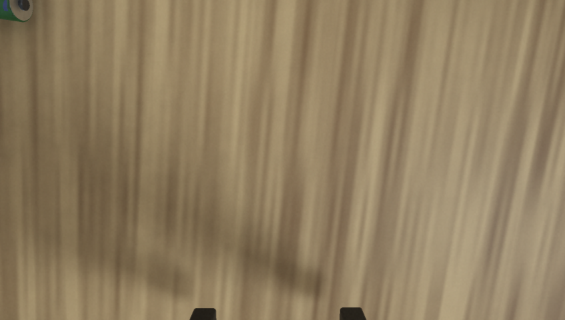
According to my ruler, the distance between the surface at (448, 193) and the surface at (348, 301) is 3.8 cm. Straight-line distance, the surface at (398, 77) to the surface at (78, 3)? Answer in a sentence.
It comes to 7.6 cm.
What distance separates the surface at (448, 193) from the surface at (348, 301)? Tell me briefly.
Straight line: 3.8 cm.
